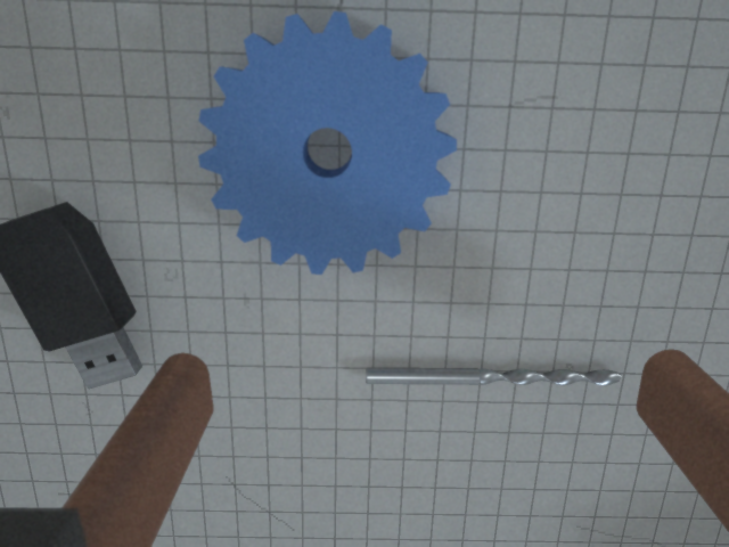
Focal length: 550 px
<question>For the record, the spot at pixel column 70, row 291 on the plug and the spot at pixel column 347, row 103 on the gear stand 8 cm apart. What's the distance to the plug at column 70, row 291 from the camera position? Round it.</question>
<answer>13 cm.</answer>
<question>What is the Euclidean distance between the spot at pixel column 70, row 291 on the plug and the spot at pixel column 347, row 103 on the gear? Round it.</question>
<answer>8 cm.</answer>
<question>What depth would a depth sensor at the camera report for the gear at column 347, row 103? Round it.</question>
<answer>12 cm.</answer>
